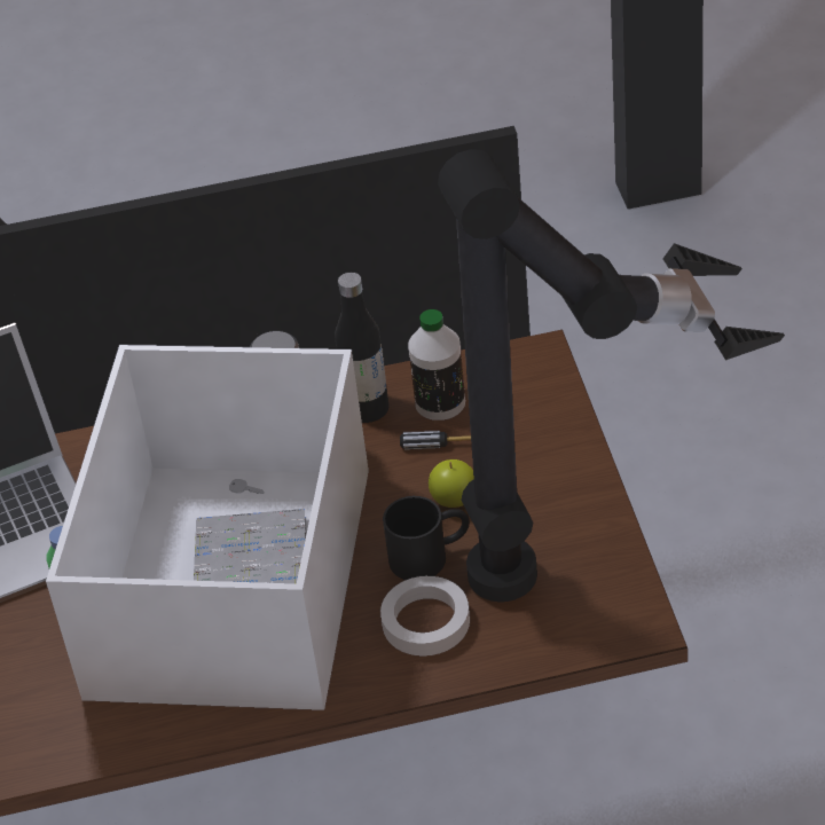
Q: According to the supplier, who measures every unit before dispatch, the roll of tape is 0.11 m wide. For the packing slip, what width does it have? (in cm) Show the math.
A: Real span ≈ 11.0 cm (your figure)
So the width is 11.0 cm.
